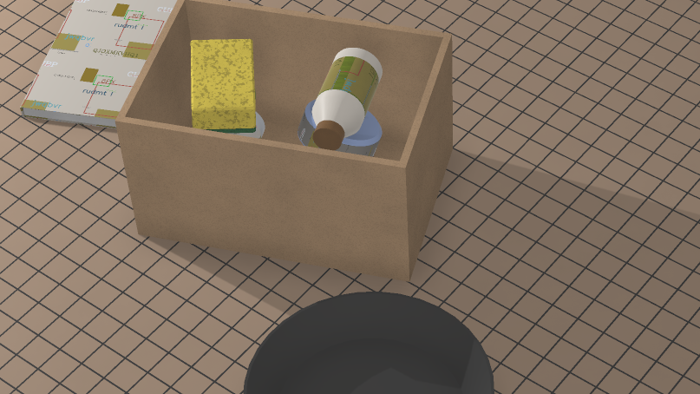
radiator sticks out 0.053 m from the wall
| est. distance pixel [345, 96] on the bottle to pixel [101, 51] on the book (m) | 0.42 |
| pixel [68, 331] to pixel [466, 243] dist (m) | 0.42 |
